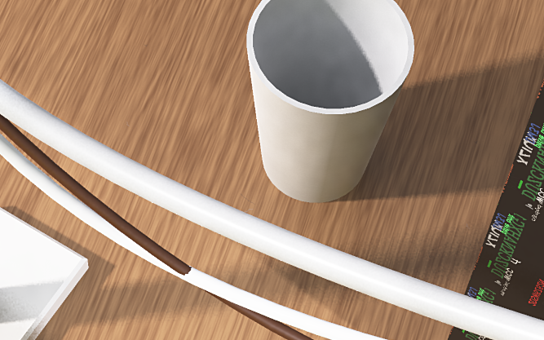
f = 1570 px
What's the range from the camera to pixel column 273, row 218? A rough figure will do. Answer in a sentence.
Its depth is about 33 inches.

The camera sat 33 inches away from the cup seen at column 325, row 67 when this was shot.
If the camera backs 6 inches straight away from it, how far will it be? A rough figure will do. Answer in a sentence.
That would be 39 inches.

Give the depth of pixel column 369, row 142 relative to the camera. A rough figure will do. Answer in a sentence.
It's 31 inches away.

